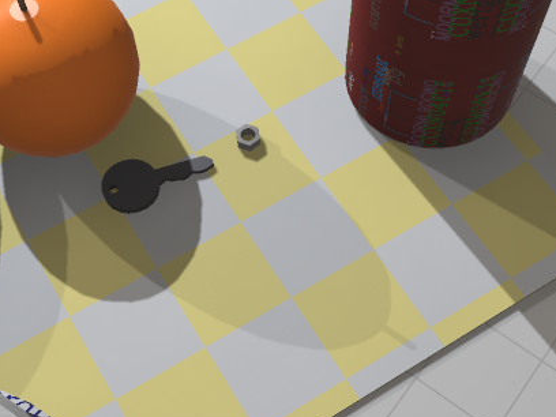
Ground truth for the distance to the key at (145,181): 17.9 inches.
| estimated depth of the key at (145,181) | 17.9 inches |
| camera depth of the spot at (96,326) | 16.7 inches |
